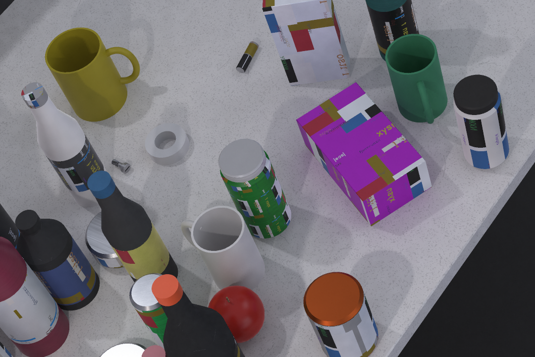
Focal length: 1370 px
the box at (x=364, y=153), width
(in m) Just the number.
0.11
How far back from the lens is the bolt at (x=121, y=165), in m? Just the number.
1.95
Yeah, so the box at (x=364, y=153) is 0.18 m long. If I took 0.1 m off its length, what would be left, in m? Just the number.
0.08
